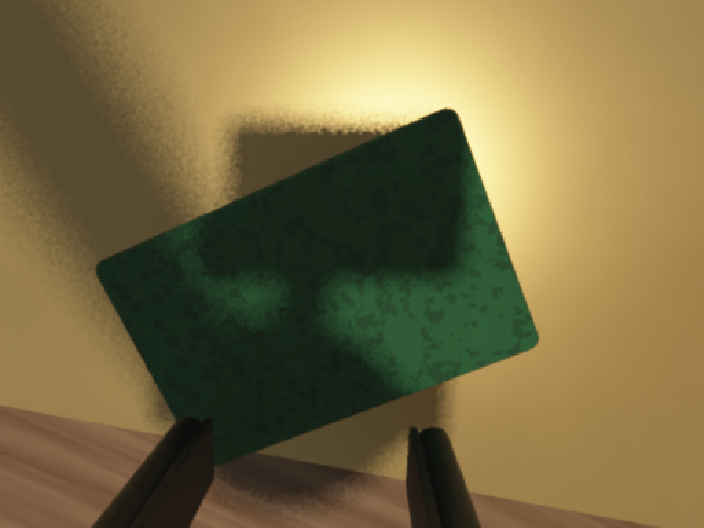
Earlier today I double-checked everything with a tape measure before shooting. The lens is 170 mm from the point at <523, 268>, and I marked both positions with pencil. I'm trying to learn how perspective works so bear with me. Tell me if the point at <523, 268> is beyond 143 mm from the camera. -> Yes
